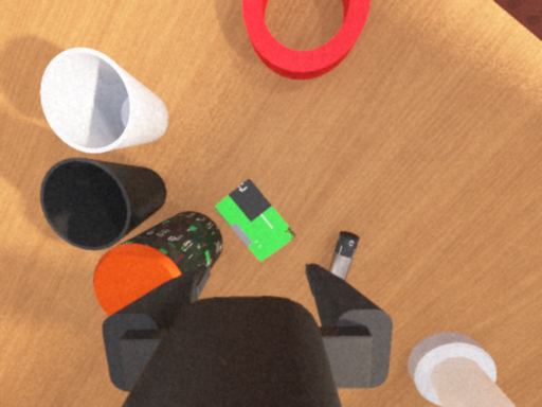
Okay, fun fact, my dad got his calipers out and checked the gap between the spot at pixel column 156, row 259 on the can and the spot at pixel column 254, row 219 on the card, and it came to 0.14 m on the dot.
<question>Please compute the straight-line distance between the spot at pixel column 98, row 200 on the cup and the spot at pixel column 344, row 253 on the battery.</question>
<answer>about 0.303 m</answer>
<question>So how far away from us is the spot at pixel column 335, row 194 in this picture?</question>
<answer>about 0.298 m</answer>
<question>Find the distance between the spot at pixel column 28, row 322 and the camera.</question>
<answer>about 0.377 m</answer>
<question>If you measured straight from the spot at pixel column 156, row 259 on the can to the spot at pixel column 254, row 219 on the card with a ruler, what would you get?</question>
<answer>0.14 m</answer>
